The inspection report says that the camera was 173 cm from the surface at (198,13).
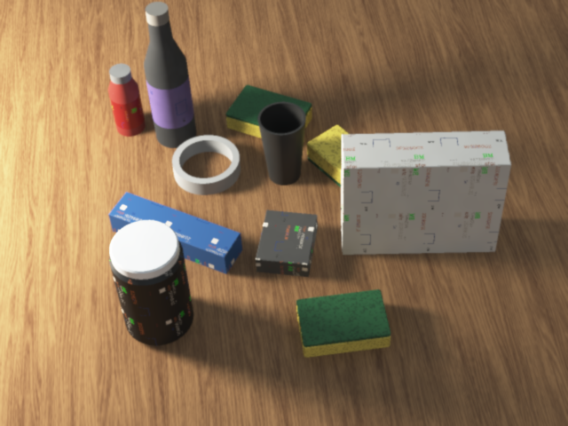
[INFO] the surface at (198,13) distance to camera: 173 cm
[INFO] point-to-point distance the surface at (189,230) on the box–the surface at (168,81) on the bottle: 21 cm
